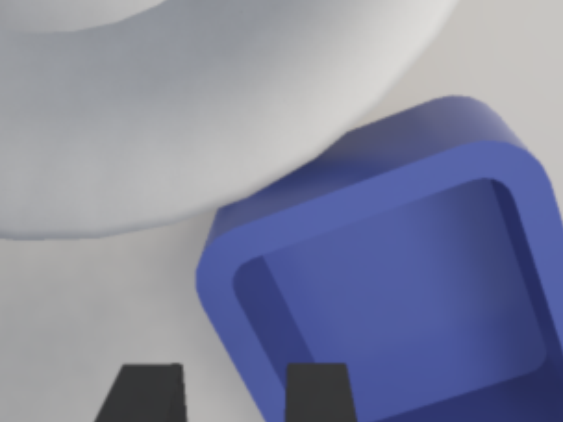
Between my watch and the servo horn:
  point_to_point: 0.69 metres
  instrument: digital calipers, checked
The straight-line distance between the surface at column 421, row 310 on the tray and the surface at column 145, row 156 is 0.085 metres.
